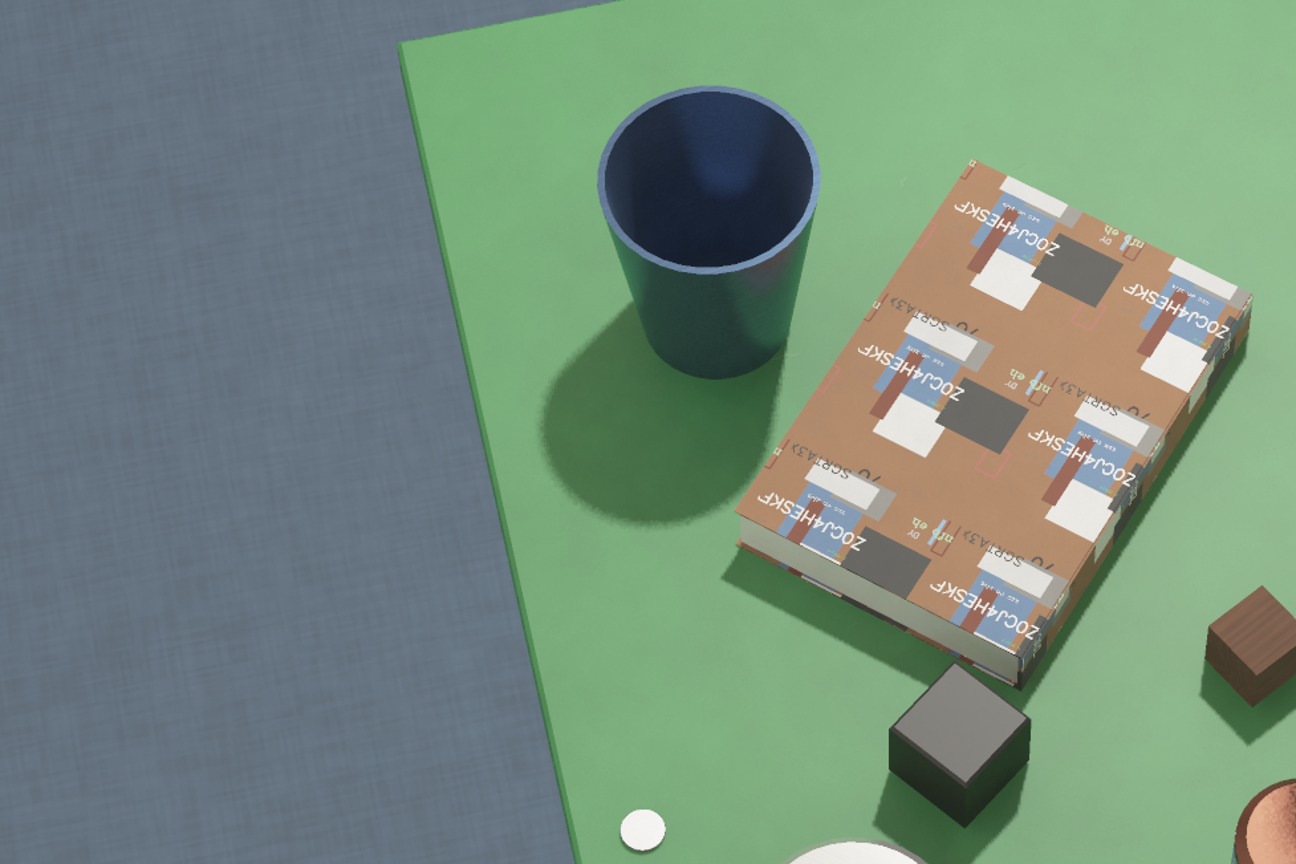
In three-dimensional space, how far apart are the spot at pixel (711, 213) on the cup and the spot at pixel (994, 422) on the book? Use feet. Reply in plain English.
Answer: ~0.5 ft
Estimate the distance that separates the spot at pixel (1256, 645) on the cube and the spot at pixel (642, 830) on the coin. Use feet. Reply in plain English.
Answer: ~0.8 ft
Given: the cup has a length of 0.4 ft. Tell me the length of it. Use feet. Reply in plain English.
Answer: I'll go with the given 0.4 ft.
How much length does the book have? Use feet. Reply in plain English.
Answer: 0.6 ft.
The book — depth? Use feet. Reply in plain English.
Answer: The depth is 6.6 ft.
